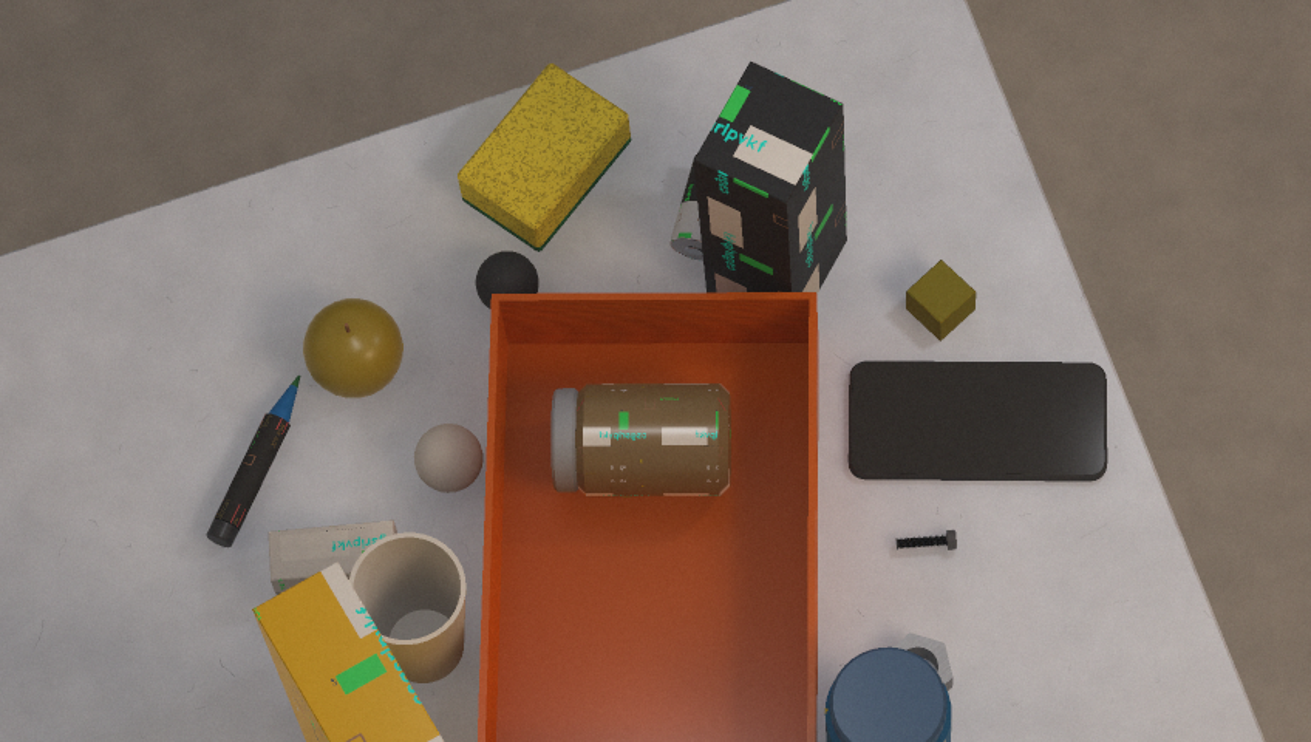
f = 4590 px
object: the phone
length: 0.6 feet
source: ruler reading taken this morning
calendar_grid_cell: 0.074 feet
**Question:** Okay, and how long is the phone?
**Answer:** According to the information above, 0.6 feet.

